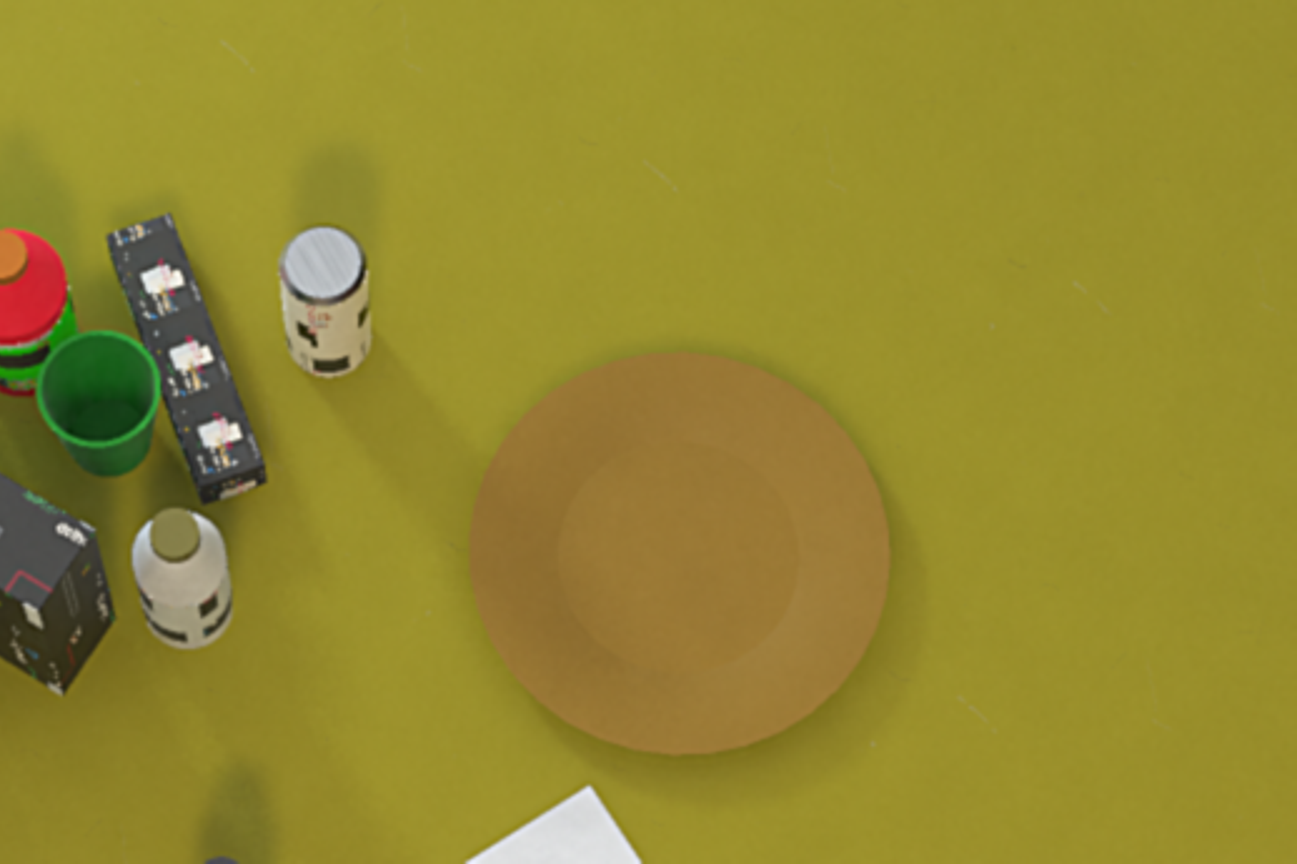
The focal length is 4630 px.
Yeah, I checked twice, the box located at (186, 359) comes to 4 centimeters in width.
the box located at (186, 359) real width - 4 centimeters.
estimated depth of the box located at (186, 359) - 297 centimeters.
